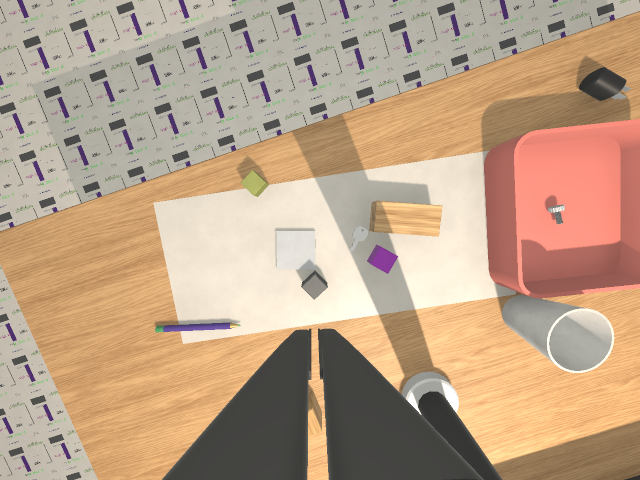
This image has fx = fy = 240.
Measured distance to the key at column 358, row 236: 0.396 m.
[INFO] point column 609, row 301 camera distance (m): 0.411
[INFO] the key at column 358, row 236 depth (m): 0.396
